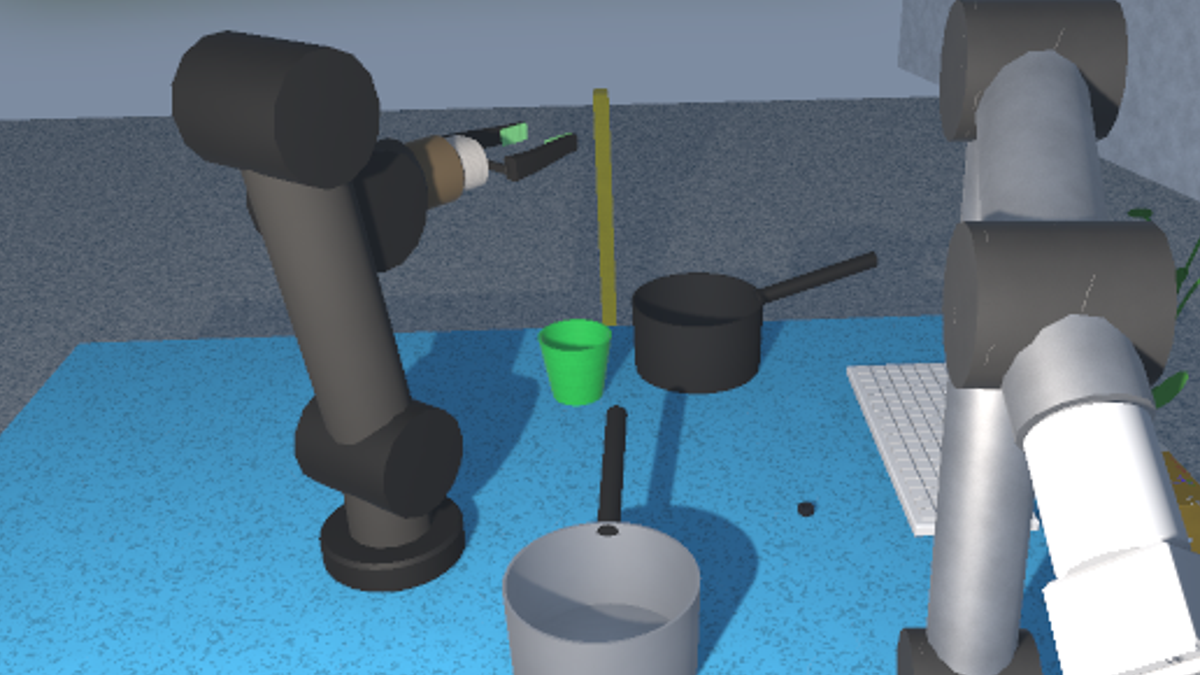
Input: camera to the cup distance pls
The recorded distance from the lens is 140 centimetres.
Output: 140 centimetres.
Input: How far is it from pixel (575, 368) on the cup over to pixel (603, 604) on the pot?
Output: 37.9 centimetres.
